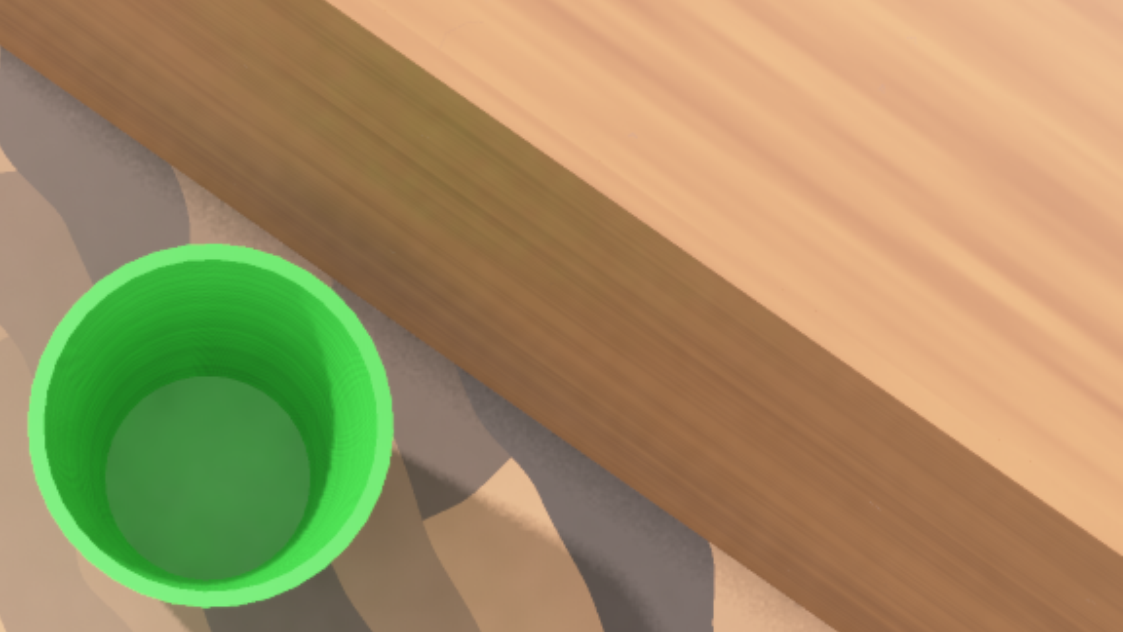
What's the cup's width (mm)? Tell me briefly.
The width across the cup works out to 69 millimeters.
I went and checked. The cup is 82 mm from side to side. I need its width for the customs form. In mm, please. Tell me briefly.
The true width of the cup is 82 millimeters.
